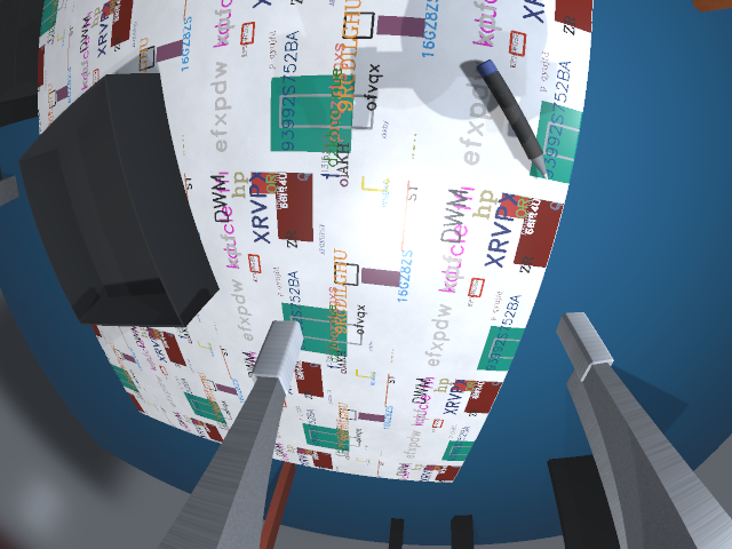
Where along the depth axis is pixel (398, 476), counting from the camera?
about 41.2 cm
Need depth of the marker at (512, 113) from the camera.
about 16.7 cm
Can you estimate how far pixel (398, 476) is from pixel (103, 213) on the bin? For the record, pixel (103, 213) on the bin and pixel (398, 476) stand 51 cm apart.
51 cm
